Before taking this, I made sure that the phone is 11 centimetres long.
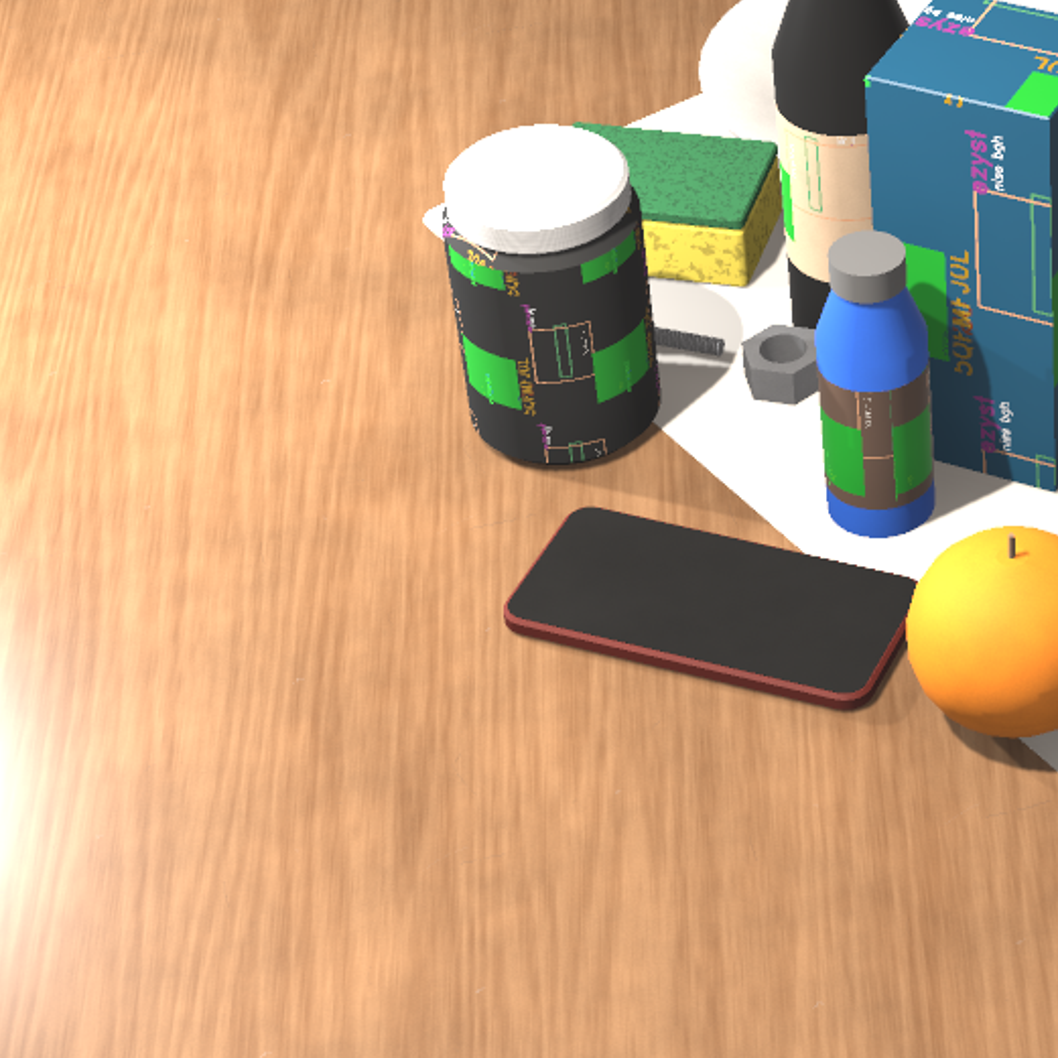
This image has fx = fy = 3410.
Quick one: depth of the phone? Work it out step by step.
Physical size = 11.0 cm (as stated)
Edge pixels: (532, 564), (898, 648)
Apparent size = sqrt((898 - 532)**2 + (648 - 564)**2) = 376 px
Distance from the camera = focal length * physical size / apparent size = 3410 * 11.0 / 376 = 99.8 cm
